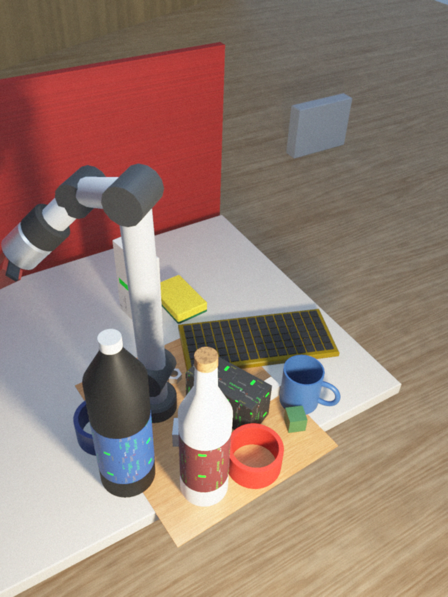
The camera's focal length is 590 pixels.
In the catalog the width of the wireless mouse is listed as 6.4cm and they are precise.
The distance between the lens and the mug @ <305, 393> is 100.8cm.
